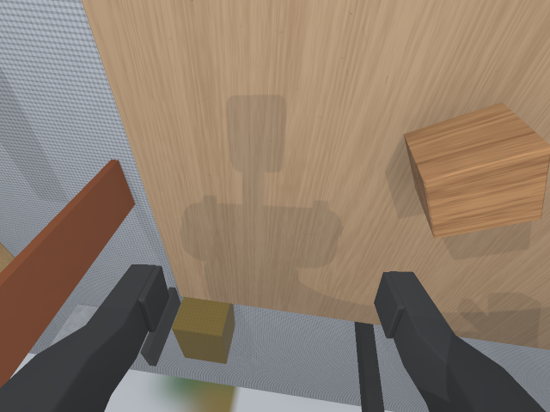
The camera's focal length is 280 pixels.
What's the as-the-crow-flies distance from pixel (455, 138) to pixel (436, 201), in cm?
4.1 cm
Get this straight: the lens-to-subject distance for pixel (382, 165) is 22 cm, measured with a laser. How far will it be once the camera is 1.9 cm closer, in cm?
20.1 cm
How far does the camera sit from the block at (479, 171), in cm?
15.2 cm
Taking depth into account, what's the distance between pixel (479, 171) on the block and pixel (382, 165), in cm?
7.4 cm
